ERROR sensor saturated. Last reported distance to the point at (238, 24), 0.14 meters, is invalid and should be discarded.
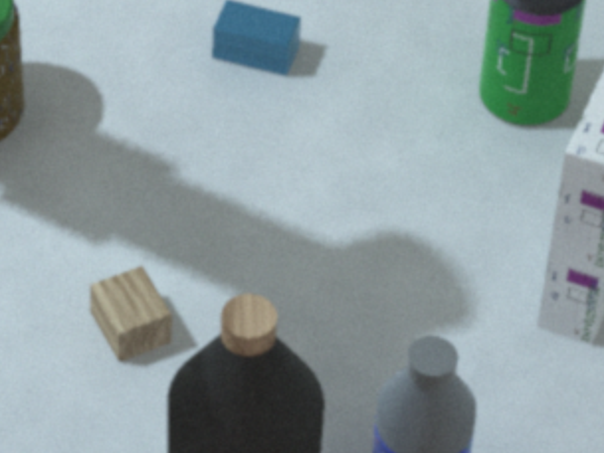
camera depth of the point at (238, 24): 2.01 meters
